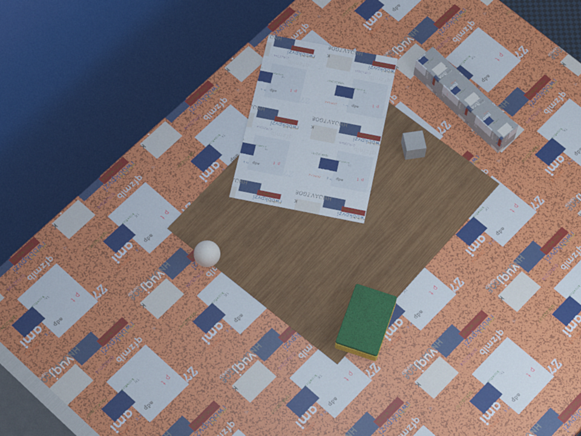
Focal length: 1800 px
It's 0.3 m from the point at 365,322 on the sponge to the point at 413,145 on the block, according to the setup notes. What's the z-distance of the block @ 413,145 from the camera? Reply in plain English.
It's 2.74 m away.
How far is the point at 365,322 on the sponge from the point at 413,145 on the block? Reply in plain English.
From what you told me, 0.3 m.
